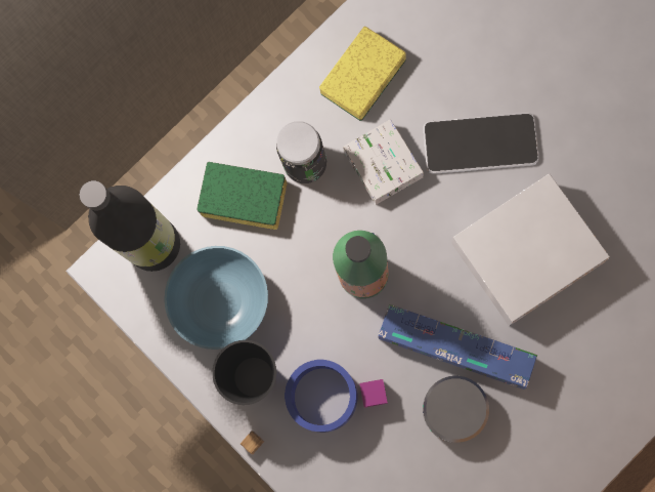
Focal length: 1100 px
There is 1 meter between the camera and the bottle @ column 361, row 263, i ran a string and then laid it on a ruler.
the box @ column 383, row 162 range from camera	1.1 meters
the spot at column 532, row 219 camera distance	1.1 meters
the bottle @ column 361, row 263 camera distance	1 meter
